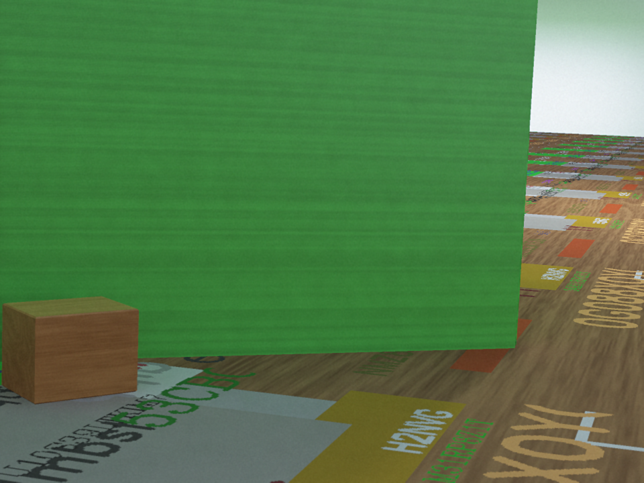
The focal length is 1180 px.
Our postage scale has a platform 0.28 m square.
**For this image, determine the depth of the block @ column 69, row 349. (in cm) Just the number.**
38.8

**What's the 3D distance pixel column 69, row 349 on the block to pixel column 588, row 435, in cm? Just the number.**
17

